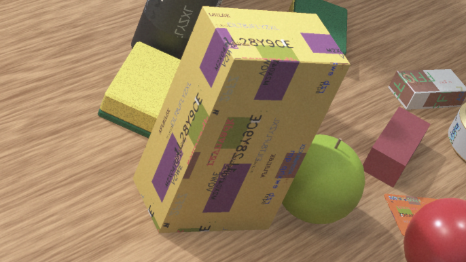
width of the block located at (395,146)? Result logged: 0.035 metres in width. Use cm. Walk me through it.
Real size ≈ 3.5 cm (as stated)
So the width is 3.5 cm.
